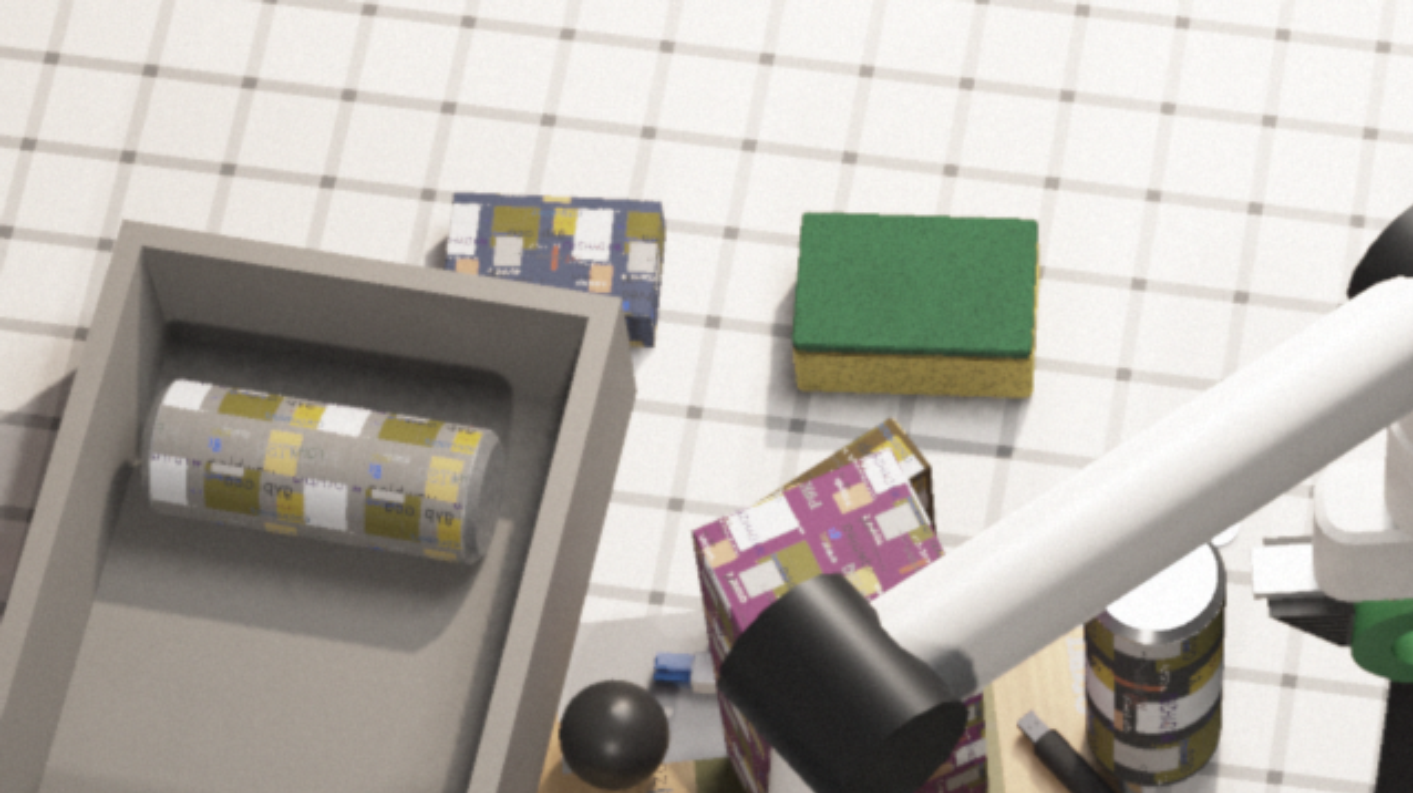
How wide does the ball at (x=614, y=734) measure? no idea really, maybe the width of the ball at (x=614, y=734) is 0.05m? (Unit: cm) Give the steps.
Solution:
Distance from the camera: about 205.7 cm
Opposite edges: (559, 735), (669, 735)
Size in the image = 669 - 559 = 110 px
Focal length: about 5390 px
Physical size = distance from the camera * size in the image / focal length = 205.7 * 110 / 5390 = 4.2 cm
